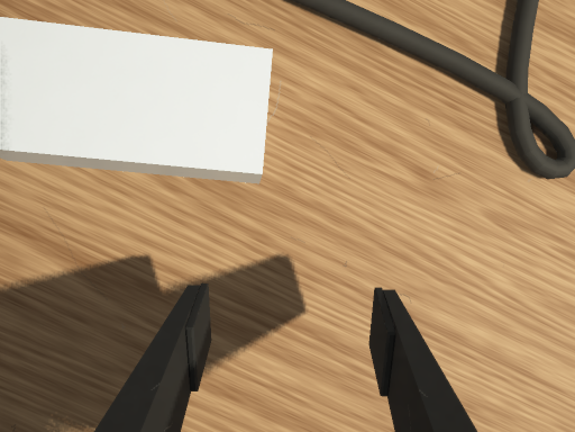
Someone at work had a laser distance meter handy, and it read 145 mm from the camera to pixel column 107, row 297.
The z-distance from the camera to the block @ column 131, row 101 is 130 mm.
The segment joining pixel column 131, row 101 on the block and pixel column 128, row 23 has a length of 37 mm.
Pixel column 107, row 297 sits 145 mm from the camera.
